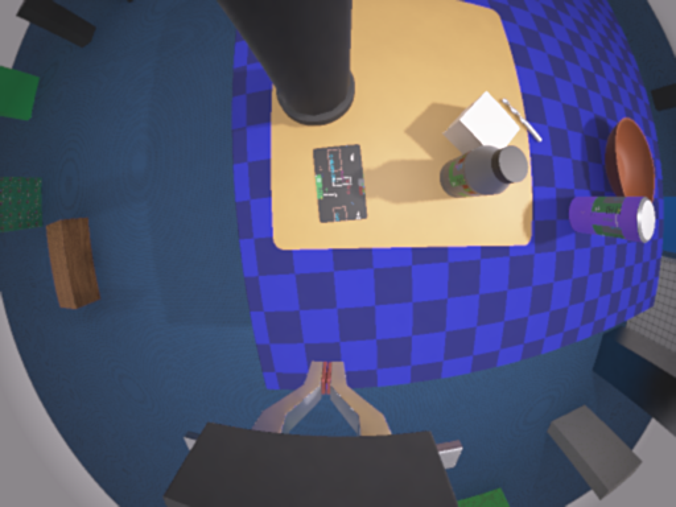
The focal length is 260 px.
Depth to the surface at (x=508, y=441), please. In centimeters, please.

~120.9 centimeters

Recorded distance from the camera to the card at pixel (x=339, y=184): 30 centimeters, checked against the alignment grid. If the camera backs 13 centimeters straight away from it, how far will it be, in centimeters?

43 centimeters

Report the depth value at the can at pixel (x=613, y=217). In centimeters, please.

~20 centimeters

